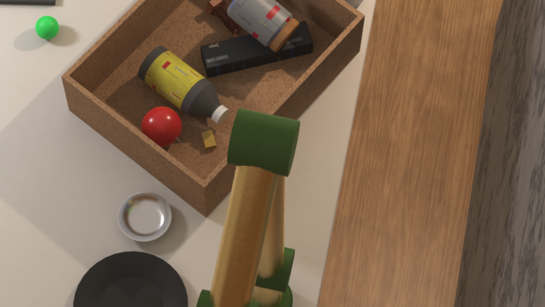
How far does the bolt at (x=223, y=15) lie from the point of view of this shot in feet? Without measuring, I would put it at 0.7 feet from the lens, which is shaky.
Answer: The depth is 8.3 feet.
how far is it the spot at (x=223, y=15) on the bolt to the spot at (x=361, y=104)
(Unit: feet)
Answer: roughly 3.5 feet
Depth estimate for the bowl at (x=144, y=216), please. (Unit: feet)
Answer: Depth: 7.9 feet.
